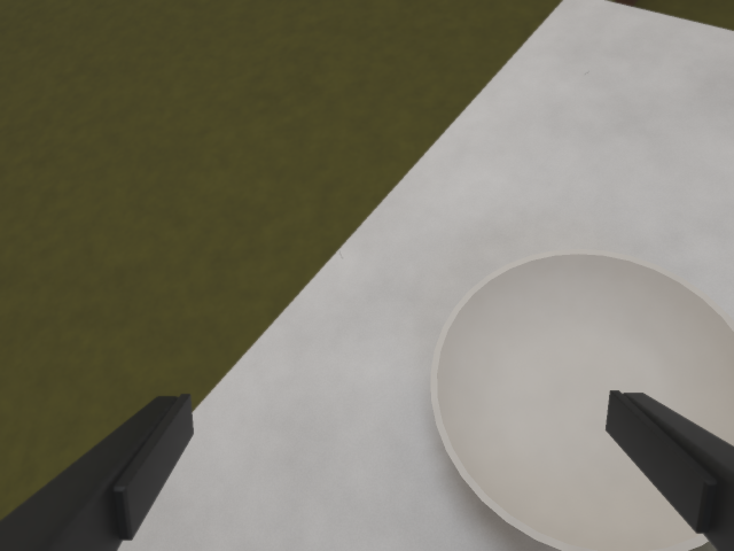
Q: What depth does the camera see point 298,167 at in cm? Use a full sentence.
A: The scene depth at point 298,167 is 167.7 cm.
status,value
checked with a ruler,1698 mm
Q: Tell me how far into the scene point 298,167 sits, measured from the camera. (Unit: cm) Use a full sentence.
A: In camera coordinates, point 298,167 has a depth of 169.8 cm.
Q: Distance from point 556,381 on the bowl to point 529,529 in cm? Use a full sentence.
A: As the crow flies, point 556,381 on the bowl to point 529,529 is 7.6 cm.
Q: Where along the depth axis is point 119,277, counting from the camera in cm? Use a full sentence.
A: Point 119,277 is at a depth of 162.1 cm.
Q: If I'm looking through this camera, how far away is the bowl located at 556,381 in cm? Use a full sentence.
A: The distance between the lens and the bowl located at 556,381 is 25.7 cm.
